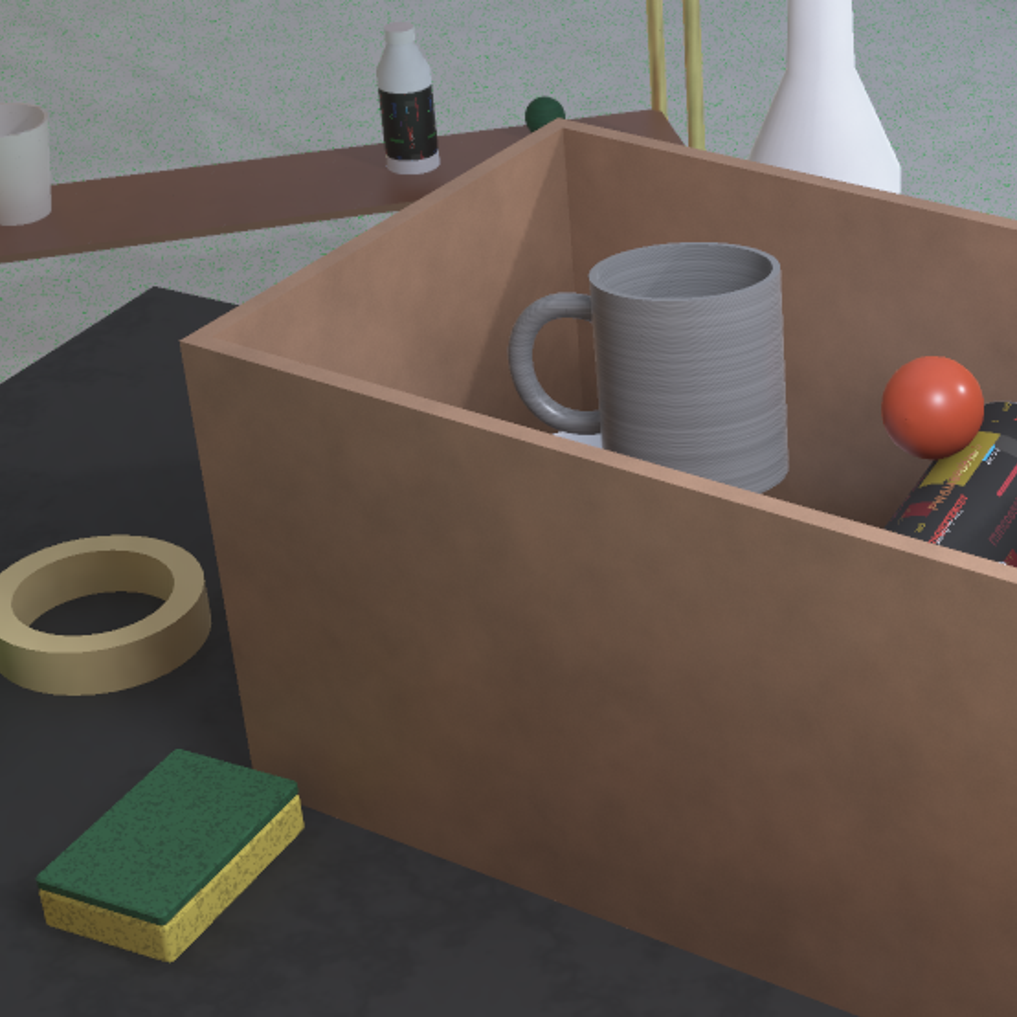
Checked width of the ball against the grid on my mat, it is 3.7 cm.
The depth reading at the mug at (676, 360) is 86.9 cm.
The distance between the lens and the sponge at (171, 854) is 92.4 cm.
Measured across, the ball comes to 3.7 cm.
